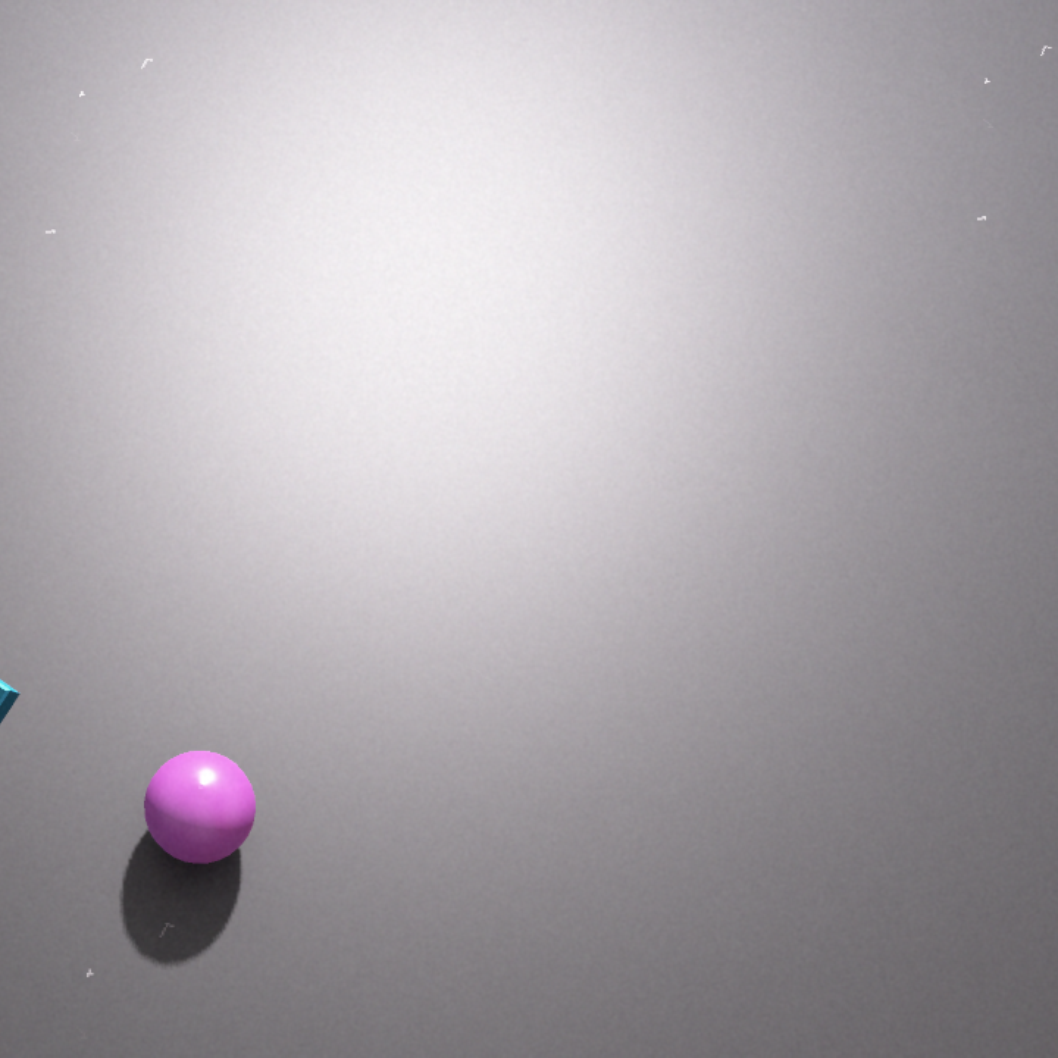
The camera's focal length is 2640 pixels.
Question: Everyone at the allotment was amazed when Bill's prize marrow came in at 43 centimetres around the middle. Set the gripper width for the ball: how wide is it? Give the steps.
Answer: Distance ≈ 66.1 cm
Endpoints: (144, 807), (254, 807)
Apparent size = 254 - 144 = 110 px
Physical size = distance * apparent size / focal length = 66.1 * 110 / 2640 = 2.8 cm
